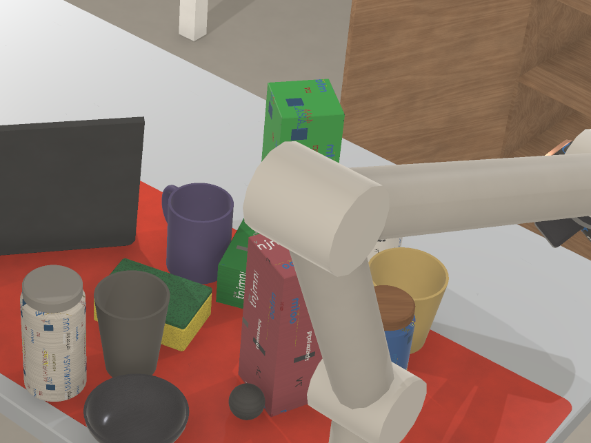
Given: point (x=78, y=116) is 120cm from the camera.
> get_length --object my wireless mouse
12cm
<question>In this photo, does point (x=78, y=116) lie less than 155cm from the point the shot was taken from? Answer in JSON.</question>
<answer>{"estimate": true}</answer>
